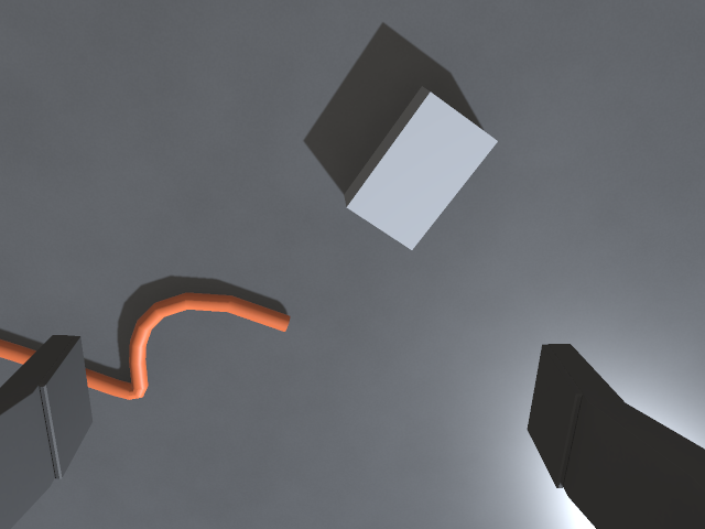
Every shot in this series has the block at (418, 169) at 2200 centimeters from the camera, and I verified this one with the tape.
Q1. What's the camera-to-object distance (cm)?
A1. Roughly 19.3 centimeters. The 2200 centimeters figure must have the wrong number or unit.

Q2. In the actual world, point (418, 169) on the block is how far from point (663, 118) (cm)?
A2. The distance is about 8.3 centimeters.

